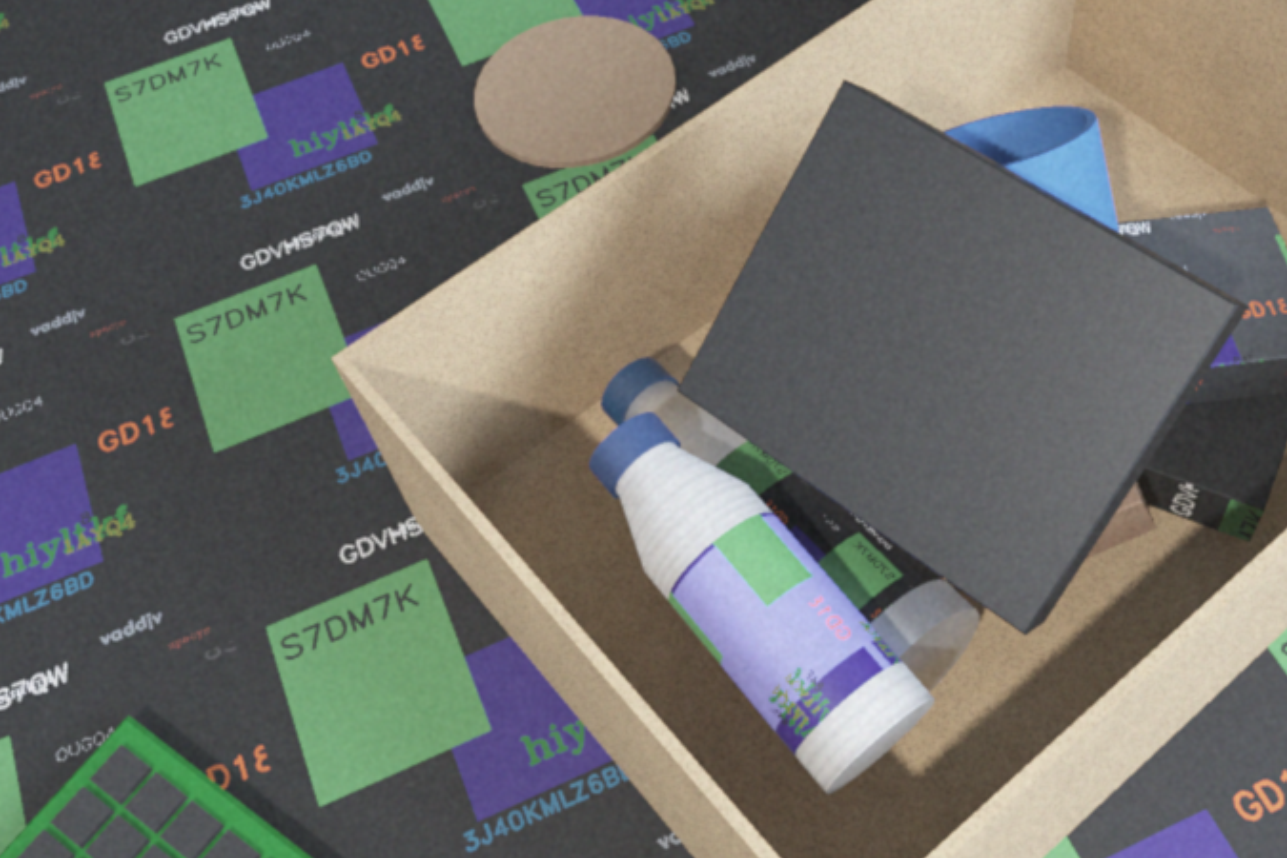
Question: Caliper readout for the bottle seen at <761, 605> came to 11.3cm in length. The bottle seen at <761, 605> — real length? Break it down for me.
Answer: Physical size = 11.3 cm (your figure)
Answer: 11.3 cm
